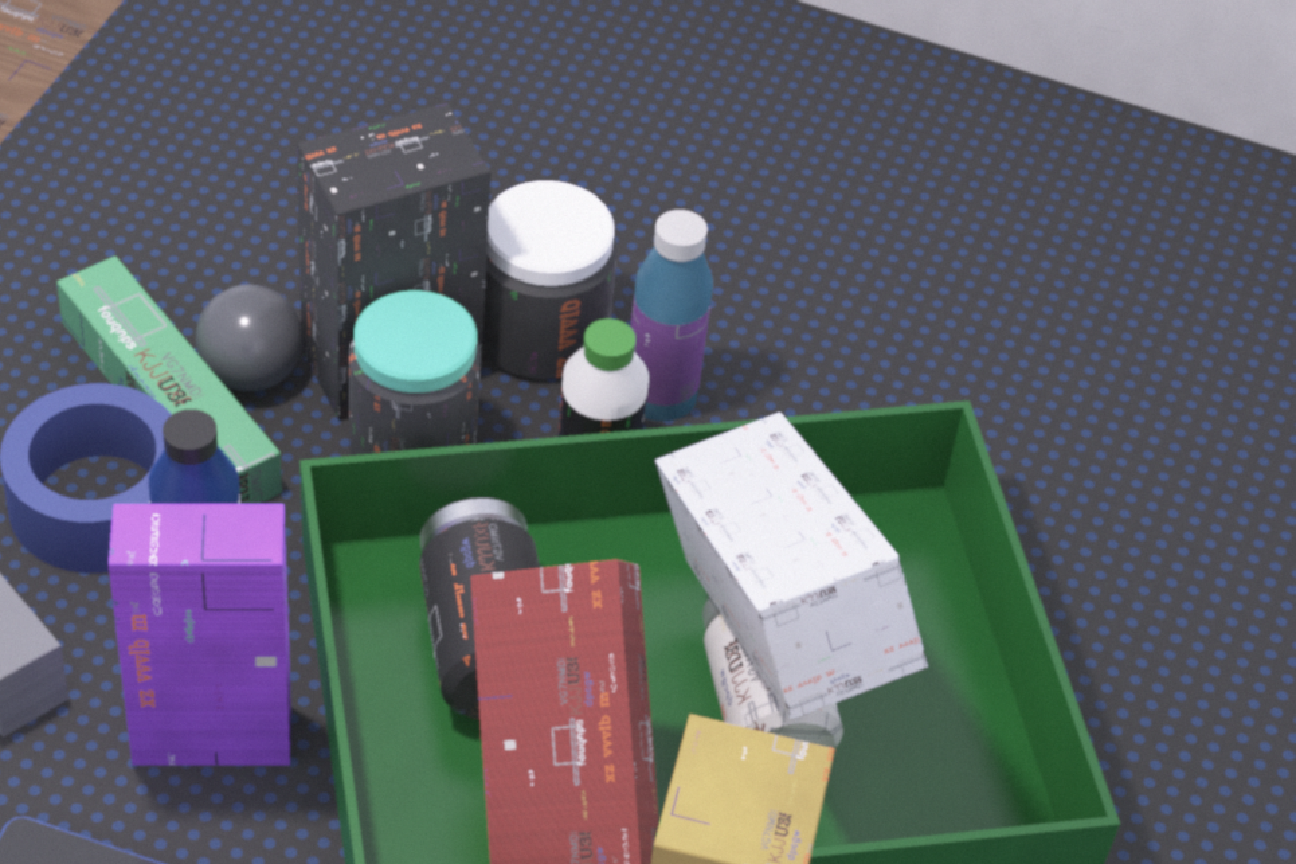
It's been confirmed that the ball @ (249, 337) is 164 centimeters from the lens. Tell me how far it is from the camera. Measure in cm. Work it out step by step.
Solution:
Distance ≈ 164.0 cm (your figure)
There's nothing to calculate: the depth is 164.0 cm.
